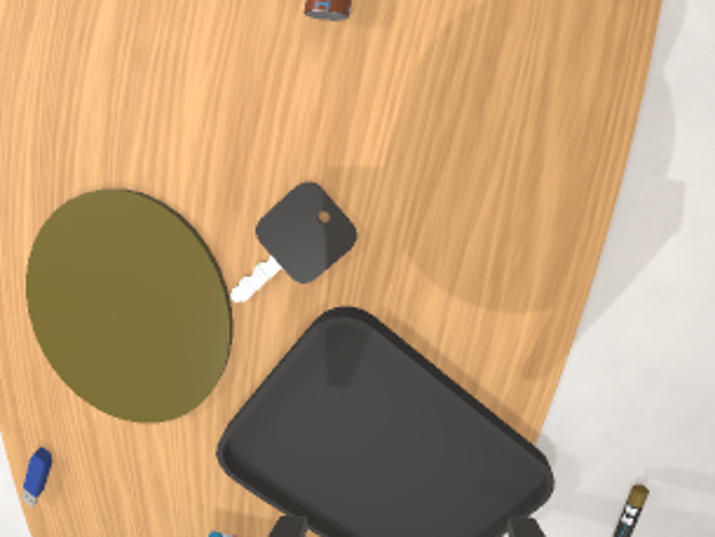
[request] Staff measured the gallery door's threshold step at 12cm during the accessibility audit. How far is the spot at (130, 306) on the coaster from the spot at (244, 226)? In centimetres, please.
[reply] 5.6 centimeters
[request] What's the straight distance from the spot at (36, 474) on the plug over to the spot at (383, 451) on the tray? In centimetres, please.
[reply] 17.8 centimeters
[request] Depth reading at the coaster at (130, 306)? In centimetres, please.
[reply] 18.1 centimeters
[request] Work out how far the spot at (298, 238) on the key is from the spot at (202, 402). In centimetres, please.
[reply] 8.1 centimeters
